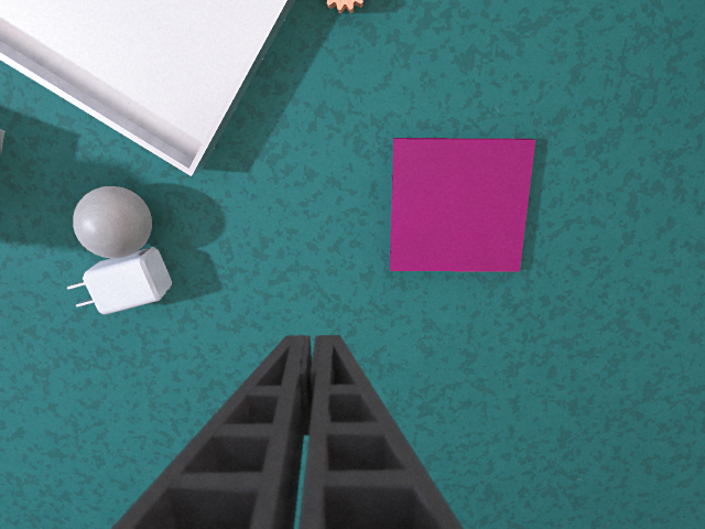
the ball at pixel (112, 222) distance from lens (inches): 11.5
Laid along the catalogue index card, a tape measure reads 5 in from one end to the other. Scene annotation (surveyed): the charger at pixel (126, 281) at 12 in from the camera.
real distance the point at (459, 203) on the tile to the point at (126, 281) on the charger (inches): 7.9
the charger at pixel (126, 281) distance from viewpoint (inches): 12
